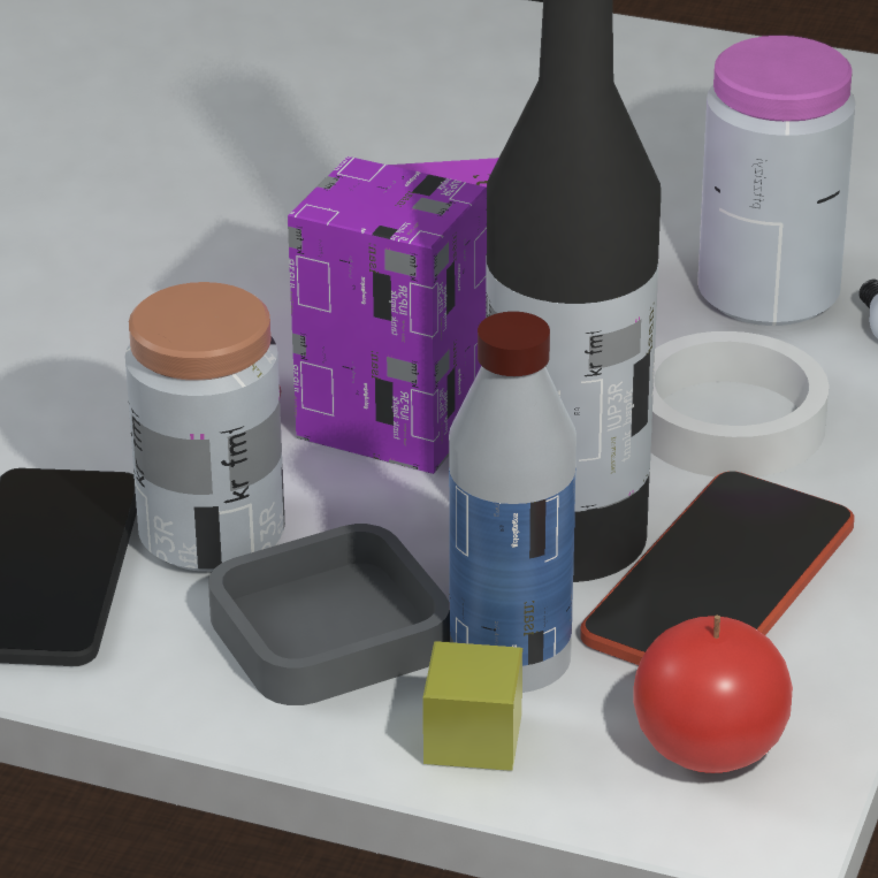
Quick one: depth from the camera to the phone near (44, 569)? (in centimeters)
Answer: Roughly 137 cm from the viewpoint.
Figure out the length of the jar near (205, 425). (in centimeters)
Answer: Somewhere around 13 cm.
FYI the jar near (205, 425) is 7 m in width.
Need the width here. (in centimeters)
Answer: I think there's been a mix-up: it looks like 7 cm, not 7 m.
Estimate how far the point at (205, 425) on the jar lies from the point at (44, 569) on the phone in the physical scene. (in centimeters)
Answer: The distance is about 11 cm.
